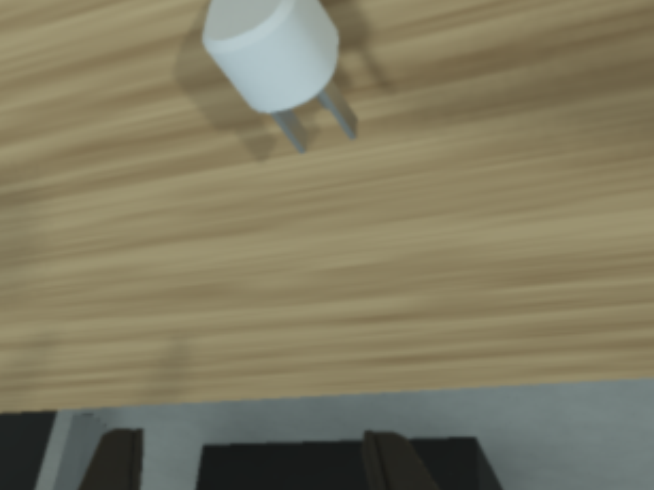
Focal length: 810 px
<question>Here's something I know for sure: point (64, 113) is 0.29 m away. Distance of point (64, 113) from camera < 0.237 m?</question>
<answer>no</answer>
